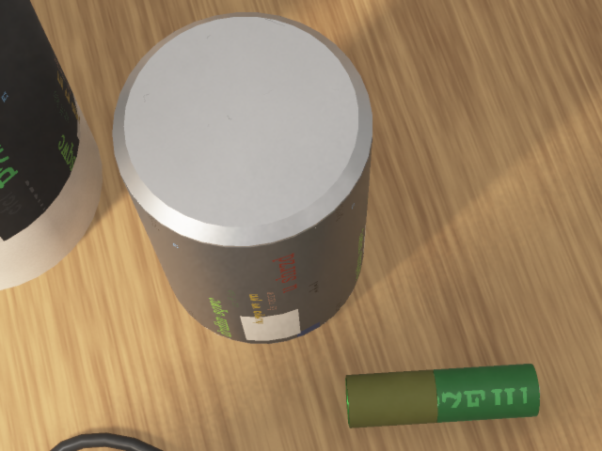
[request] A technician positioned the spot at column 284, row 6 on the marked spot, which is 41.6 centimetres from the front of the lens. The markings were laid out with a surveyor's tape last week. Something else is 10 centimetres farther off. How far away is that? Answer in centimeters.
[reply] 51.6 centimetres
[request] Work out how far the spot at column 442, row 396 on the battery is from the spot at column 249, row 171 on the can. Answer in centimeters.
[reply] 10.9 centimetres
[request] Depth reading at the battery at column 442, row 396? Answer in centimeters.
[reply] 34.3 centimetres
